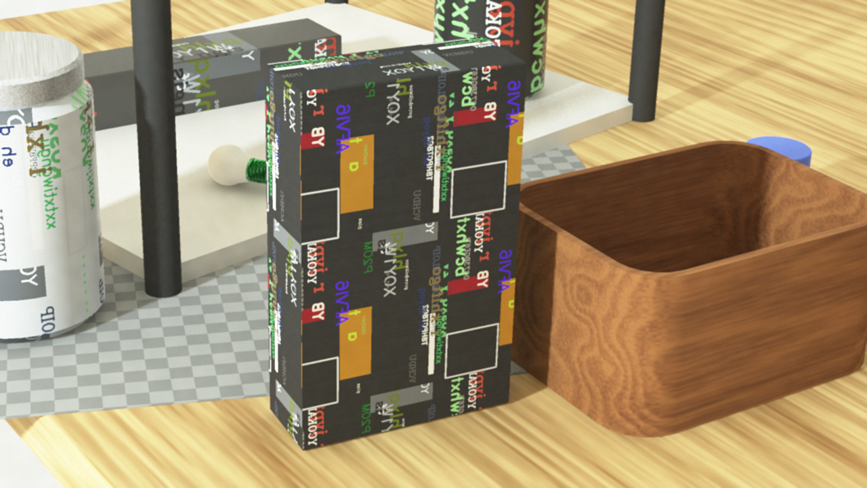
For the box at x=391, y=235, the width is 11 centimetres.
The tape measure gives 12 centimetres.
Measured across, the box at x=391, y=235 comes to 12 centimetres.
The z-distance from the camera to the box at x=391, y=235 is 76 centimetres.
